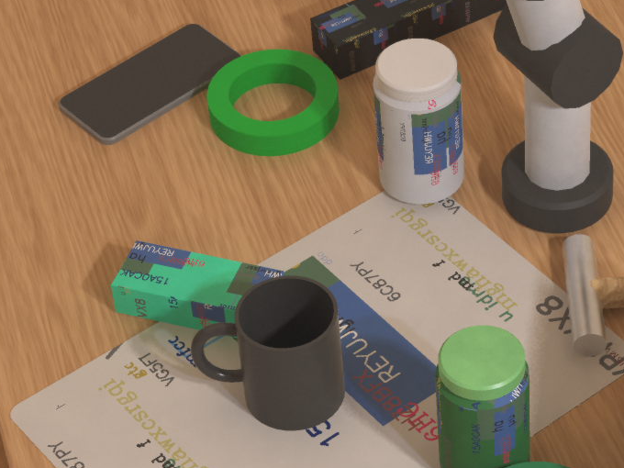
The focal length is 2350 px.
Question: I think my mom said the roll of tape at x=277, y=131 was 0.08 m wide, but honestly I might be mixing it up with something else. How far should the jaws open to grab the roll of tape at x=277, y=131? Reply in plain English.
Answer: Probably around 0.11 m.

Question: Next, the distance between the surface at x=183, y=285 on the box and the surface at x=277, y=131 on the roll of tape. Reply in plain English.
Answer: About 0.2 m, straight-line.

